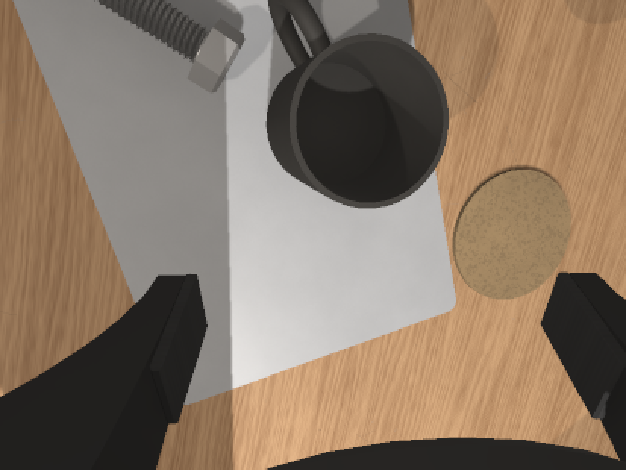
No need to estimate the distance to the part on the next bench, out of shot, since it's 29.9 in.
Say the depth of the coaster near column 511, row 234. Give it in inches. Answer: 13 in
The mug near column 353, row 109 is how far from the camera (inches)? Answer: 11.2 in
